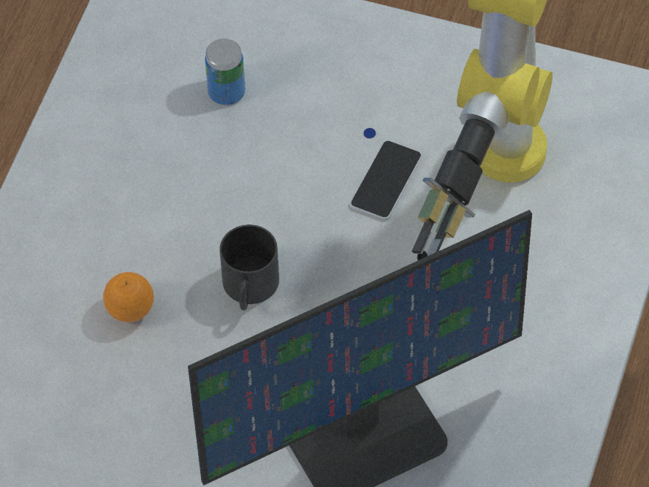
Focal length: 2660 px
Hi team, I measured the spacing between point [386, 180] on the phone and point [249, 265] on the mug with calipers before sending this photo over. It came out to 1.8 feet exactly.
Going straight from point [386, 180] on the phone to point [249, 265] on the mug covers 1.8 feet.
